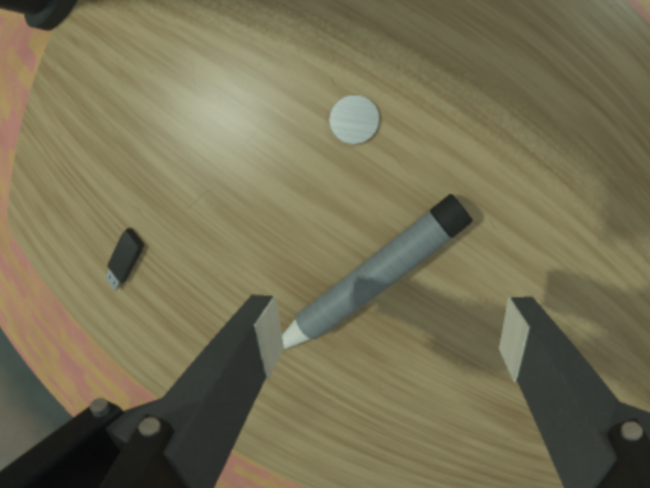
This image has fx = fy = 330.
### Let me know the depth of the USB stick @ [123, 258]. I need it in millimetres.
193 mm.

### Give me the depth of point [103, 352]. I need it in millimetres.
241 mm.

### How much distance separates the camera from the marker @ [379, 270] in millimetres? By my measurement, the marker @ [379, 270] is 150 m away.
Roughly 147 mm. The 150 m figure must have the wrong number or unit.

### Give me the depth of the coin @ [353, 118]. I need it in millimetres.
144 mm.

